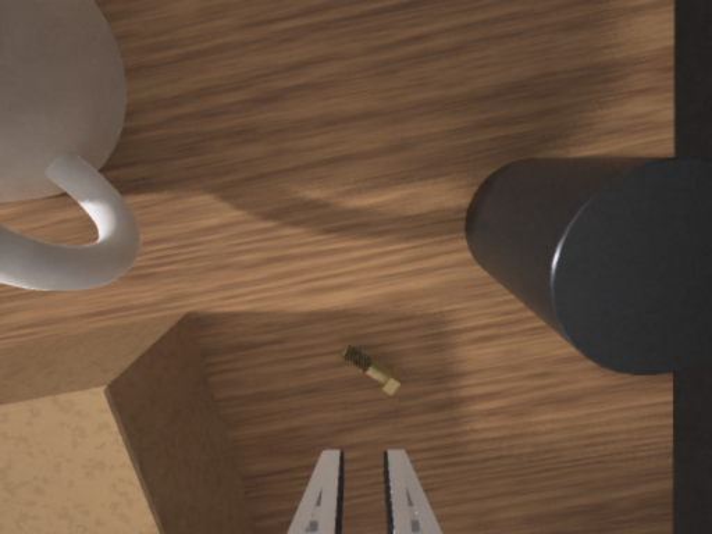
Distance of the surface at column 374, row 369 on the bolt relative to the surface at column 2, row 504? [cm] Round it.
11

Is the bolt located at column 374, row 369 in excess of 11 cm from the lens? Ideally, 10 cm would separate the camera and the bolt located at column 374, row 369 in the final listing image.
Yes

